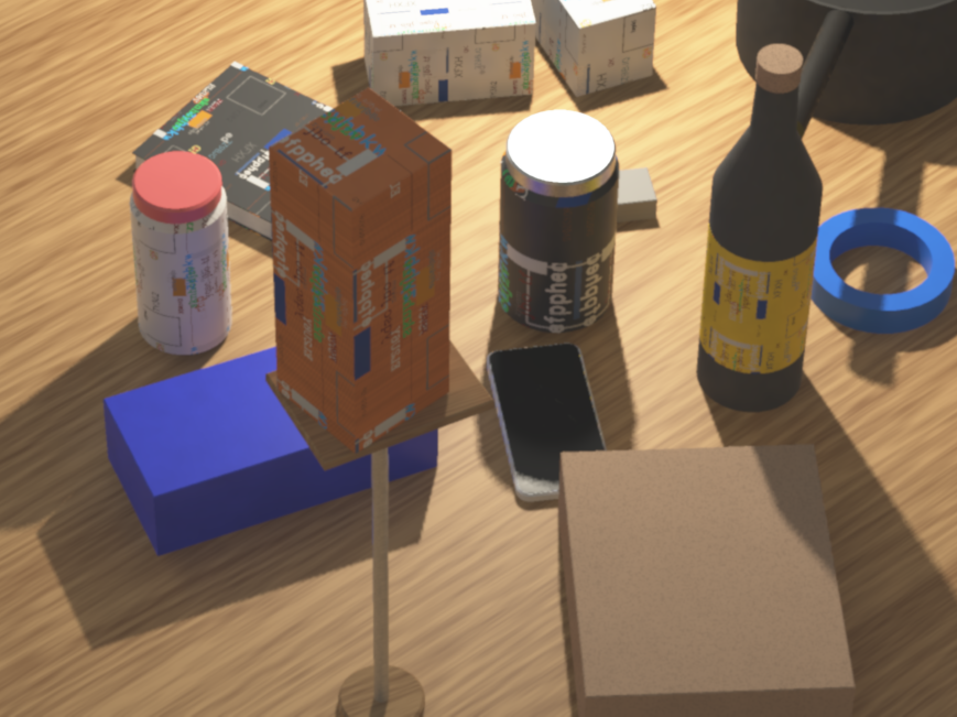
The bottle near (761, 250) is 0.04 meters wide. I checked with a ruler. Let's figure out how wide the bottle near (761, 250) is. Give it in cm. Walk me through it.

Actual size ≈ 4.0 cm (as stated)
Answer: 4.0 cm
